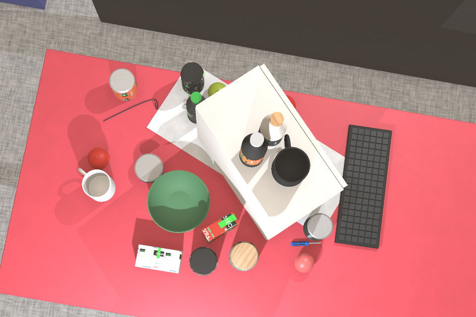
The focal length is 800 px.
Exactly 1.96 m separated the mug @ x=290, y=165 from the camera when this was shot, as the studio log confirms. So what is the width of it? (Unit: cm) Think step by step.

Distance from the camera ~ 196.0 cm (as stated)
Opposite edges: (276, 156), (309, 170)
Size in the image = sqrt((309 - 276)**2 + (170 - 156)**2) = 36 px
Physical size = distance from the camera * size in the image / focal length = 196.0 * 36 / 800 = 8.8 cm
